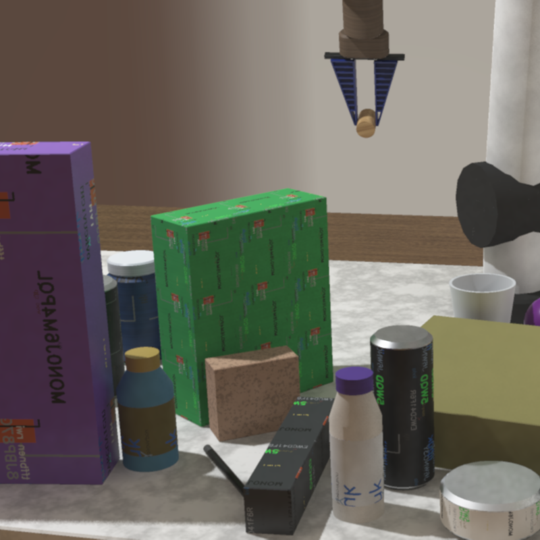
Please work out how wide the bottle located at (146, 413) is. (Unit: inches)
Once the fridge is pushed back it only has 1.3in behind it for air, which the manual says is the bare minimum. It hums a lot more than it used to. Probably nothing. 1.9in
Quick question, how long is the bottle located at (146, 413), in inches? 4.4in.
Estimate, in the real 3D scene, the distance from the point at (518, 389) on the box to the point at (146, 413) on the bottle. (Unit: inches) ~13.1in
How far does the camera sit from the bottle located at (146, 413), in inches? Estimated at 41.5in.
